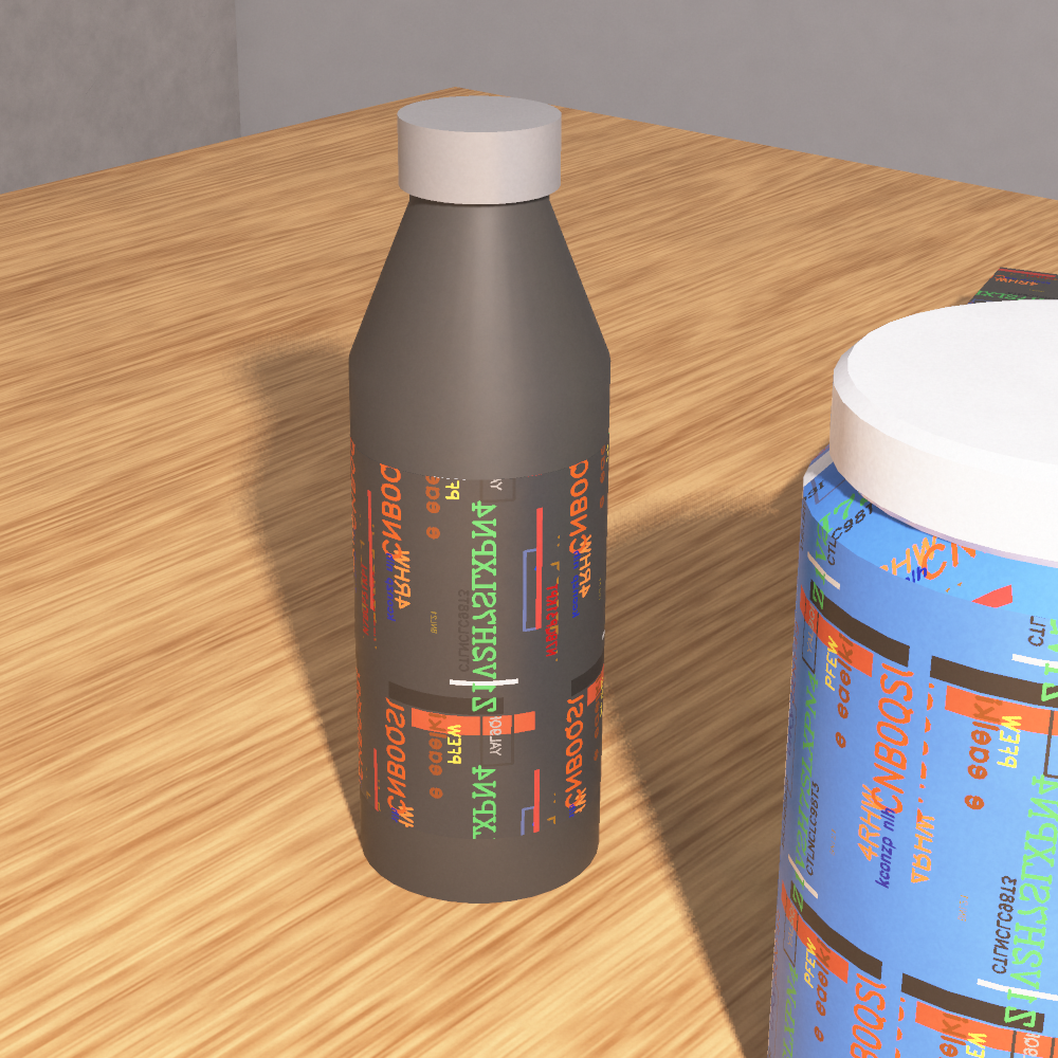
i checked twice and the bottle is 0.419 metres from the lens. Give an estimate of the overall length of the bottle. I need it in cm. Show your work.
Distance ≈ 41.9 cm, as given
Endpoints: (479, 96), (479, 903)
Span in the image = 903 - 96 = 807 px
Focal length ≈ 2170 px
Physical span = distance · span in the image / focal length = 41.9 · 807 / 2170 = 15.6 cm
